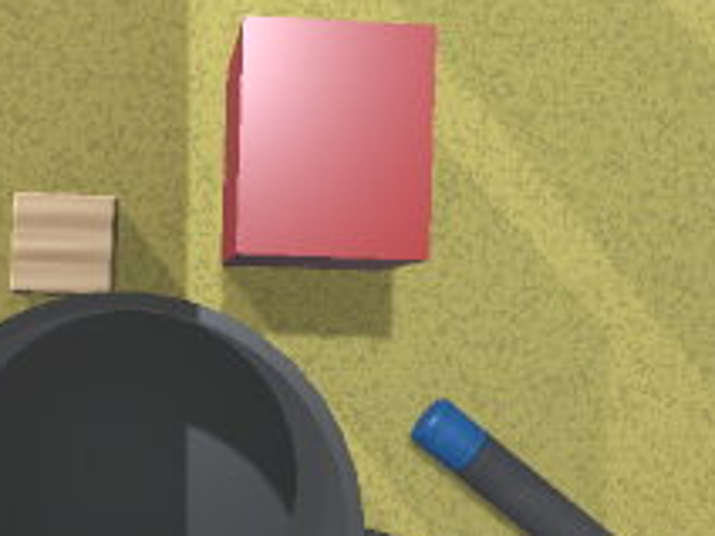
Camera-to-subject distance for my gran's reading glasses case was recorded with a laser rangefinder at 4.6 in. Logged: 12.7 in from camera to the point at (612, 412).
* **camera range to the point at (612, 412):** 12.7 in
